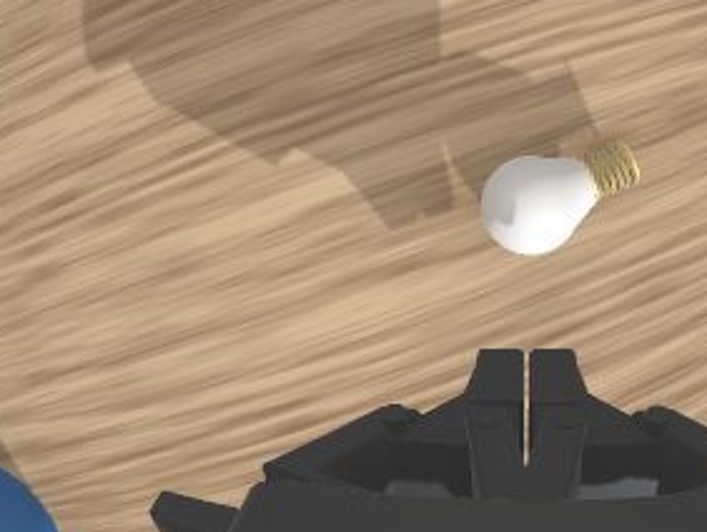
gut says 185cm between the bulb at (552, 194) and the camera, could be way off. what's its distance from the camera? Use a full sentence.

The depth at the bulb at (552, 194) is 12cm.

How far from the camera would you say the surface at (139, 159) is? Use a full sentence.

The camera sees the surface at (139, 159) at a depth of 15cm.

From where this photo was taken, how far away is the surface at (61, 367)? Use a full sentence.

Measured from the camera, the surface at (61, 367) is 16cm away.

